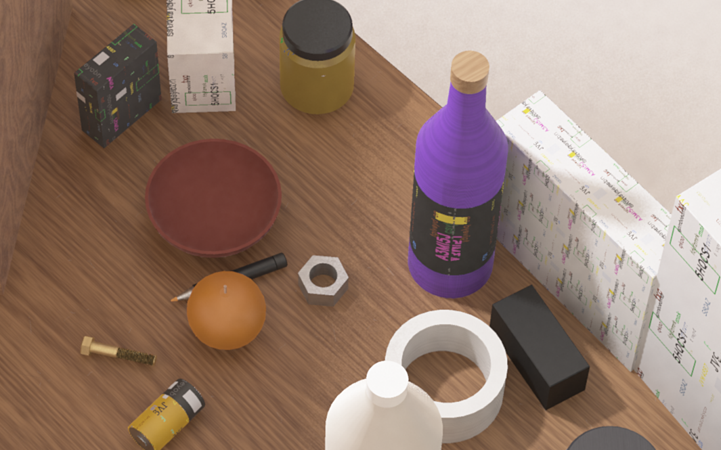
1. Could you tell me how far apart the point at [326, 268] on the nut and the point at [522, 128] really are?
0.23m
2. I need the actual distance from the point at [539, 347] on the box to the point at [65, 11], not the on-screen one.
0.56m
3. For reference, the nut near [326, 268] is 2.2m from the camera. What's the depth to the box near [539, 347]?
2.12m
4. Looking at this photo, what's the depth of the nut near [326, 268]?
2.2m
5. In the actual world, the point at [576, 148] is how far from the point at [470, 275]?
0.16m
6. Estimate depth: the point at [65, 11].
2.32m
